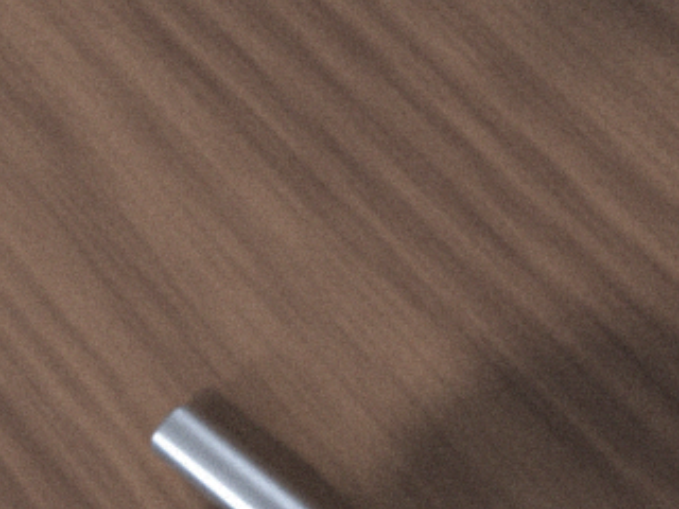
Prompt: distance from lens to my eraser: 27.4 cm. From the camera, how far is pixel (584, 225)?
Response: 13.4 cm

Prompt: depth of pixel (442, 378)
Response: 13.1 cm

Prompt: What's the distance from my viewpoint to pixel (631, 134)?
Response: 13.6 cm

